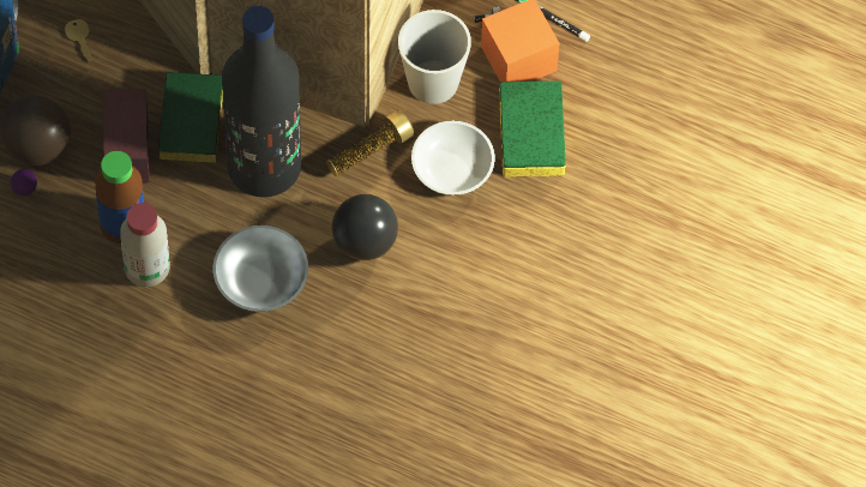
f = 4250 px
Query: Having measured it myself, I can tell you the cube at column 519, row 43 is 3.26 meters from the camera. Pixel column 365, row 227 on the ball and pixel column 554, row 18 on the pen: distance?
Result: 0.25 meters
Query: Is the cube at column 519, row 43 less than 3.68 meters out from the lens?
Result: yep
